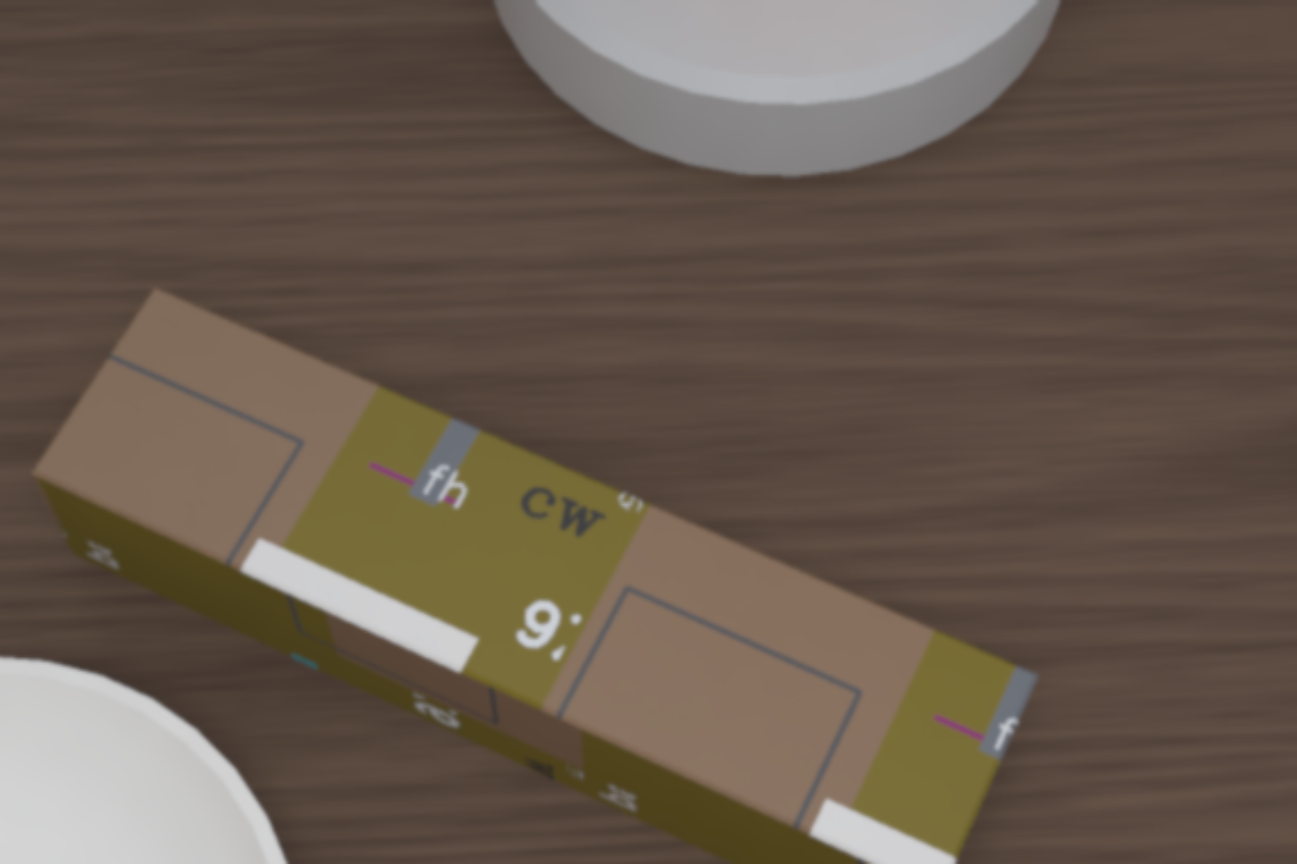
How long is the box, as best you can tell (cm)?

~19cm.

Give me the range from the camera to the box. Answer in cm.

~43.3cm.

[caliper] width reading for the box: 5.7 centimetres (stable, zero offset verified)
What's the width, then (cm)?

5.7cm.

